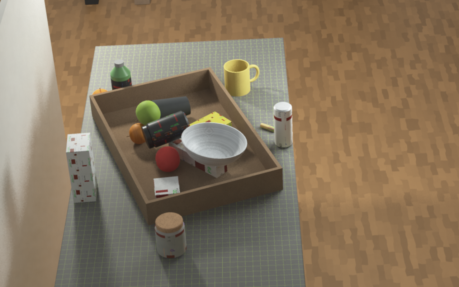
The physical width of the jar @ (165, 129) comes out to 0.07m.
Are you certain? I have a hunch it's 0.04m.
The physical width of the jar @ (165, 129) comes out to 0.07m.
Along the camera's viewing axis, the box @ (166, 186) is 3.33m out.
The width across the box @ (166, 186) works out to 0.07m.
